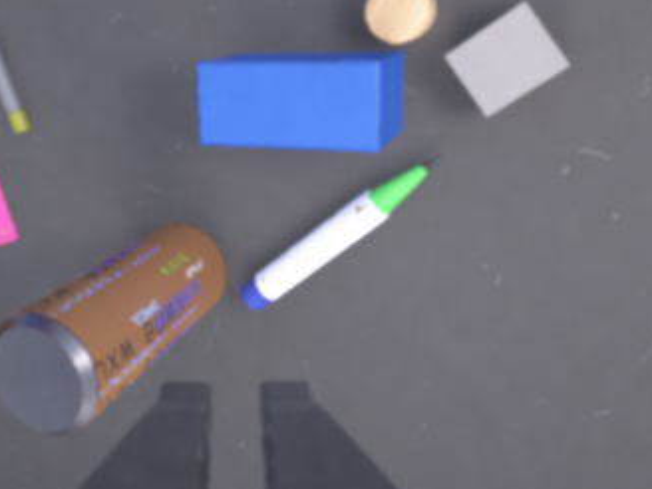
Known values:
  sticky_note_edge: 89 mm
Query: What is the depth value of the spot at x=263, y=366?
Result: 401 mm
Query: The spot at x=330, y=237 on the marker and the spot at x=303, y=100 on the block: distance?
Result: 83 mm
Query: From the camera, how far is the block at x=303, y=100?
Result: 287 mm
